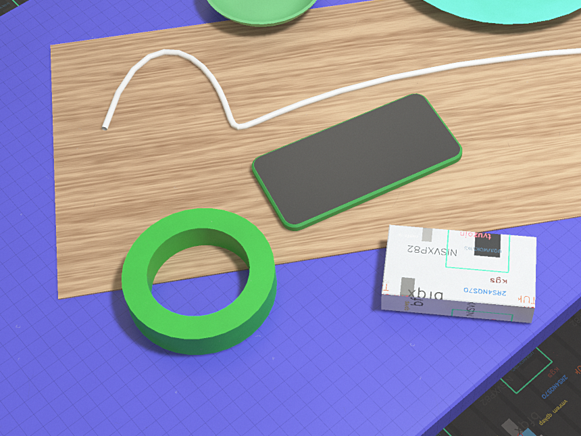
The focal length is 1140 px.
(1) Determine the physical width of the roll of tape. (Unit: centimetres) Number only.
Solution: 11.1
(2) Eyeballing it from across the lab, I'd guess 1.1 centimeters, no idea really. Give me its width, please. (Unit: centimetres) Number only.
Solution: 11.1
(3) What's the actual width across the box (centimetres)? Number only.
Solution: 6.5
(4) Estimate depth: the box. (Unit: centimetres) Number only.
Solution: 83.7
